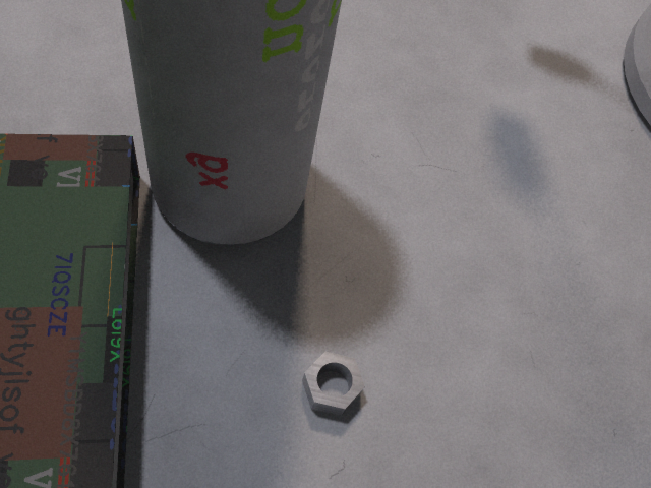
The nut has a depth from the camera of 226 mm.
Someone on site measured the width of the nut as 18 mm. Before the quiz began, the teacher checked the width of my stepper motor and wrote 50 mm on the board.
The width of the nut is 18 mm.
